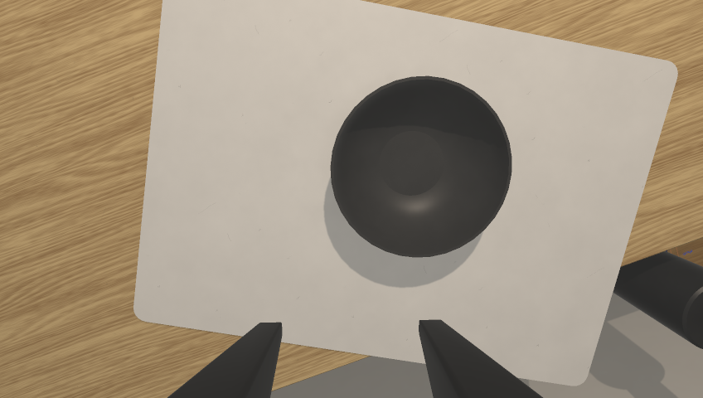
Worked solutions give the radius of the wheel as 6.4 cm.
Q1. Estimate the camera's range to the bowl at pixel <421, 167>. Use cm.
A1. Estimated at 49 cm.

